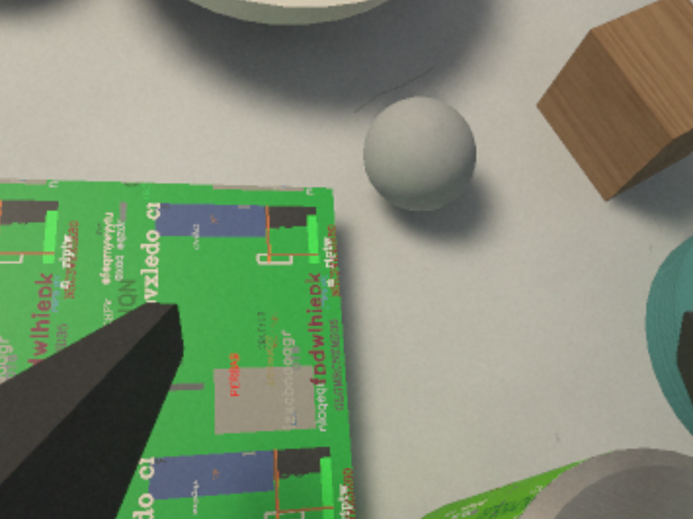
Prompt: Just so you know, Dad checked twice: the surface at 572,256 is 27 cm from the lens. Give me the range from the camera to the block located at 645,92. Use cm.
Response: Roughly 24.5 cm

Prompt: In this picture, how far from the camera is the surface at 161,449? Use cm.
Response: Roughly 20.7 cm

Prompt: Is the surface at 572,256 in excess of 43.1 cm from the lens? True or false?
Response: False

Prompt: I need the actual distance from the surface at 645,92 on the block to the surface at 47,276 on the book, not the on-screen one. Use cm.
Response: Roughly 18.8 cm

